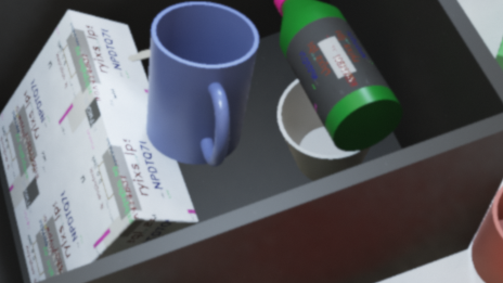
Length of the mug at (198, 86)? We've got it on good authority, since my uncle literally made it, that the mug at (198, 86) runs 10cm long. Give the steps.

Real span ≈ 10.0 cm (given)
No estimate is needed, so the answer is 10.0 cm.
